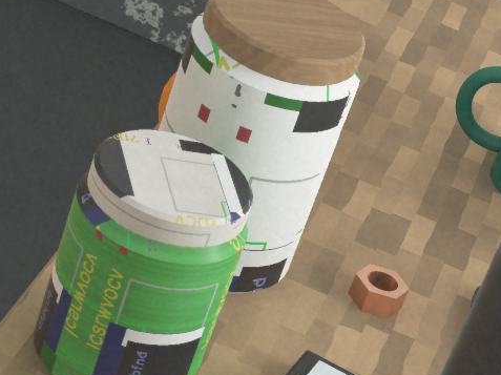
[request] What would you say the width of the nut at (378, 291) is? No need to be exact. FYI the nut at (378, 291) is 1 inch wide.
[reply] 1 inch.
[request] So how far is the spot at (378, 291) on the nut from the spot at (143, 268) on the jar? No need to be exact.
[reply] 7 inches.
